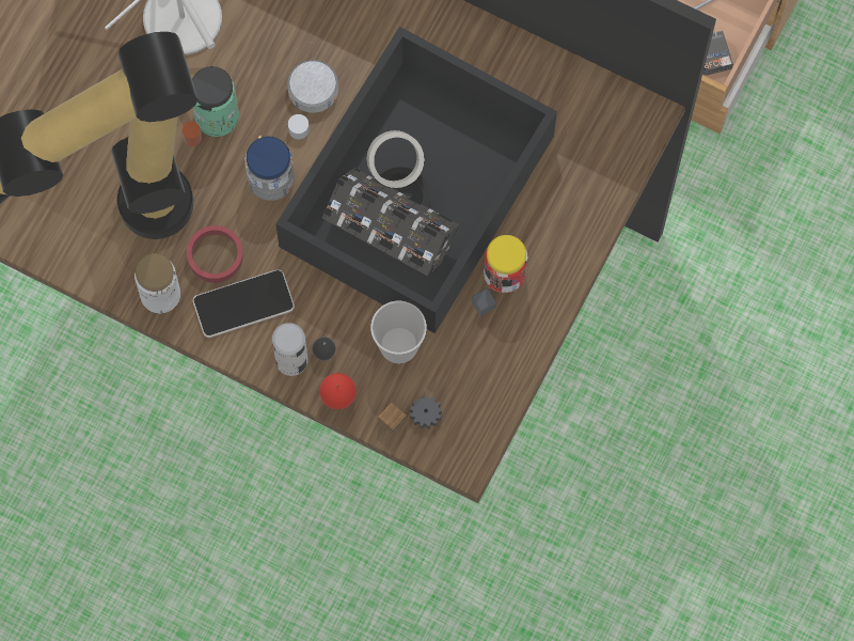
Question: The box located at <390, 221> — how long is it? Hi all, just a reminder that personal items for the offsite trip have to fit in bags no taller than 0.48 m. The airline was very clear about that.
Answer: 0.21 m

